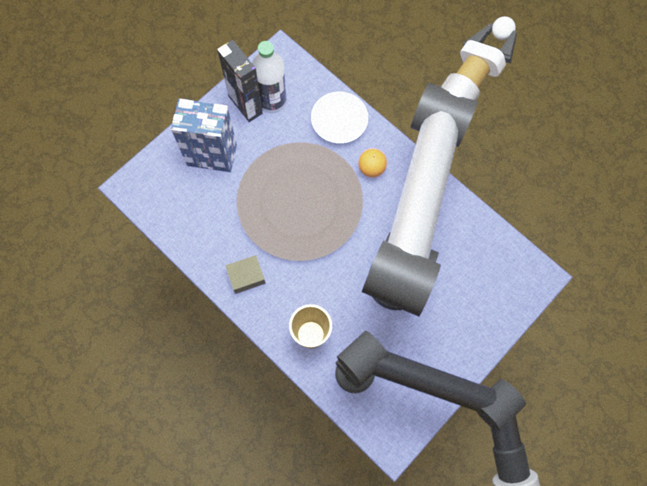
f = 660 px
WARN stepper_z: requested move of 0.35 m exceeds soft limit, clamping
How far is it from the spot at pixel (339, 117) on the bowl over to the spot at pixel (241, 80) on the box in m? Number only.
0.26

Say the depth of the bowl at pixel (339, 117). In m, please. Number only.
1.47

